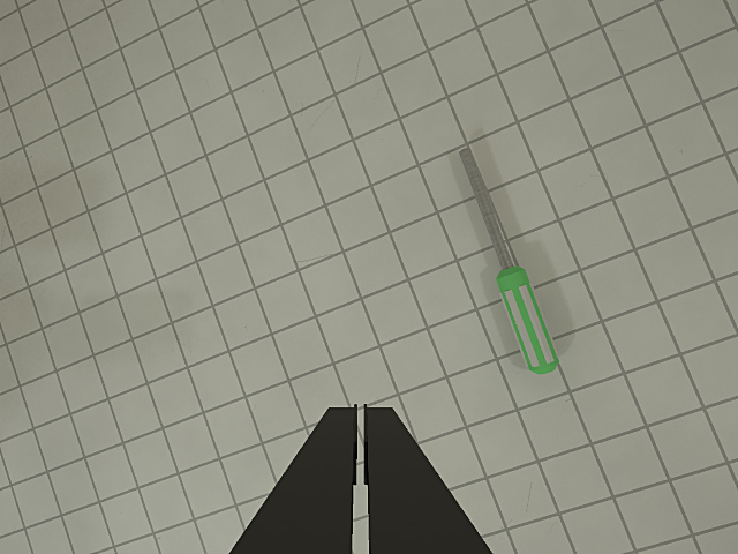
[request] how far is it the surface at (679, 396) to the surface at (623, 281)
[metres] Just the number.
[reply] 0.06
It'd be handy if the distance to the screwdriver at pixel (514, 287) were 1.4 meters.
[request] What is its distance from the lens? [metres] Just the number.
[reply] 0.24
